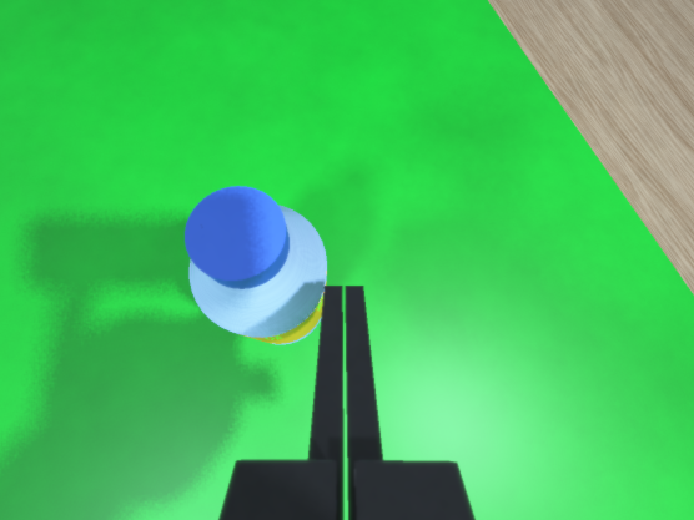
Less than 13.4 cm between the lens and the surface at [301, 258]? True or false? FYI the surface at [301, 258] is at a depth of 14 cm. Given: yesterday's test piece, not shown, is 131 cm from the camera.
False.
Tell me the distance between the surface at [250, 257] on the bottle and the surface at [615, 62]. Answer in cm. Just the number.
183
